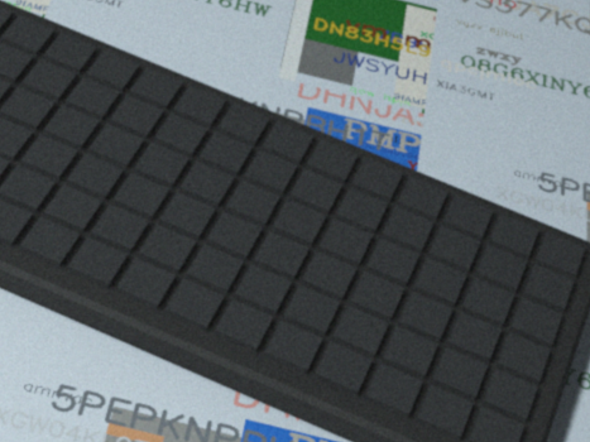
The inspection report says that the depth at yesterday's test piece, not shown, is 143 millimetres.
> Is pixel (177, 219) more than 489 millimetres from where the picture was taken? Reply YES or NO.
YES.
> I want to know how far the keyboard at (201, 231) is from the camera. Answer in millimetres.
About 578 millimetres.
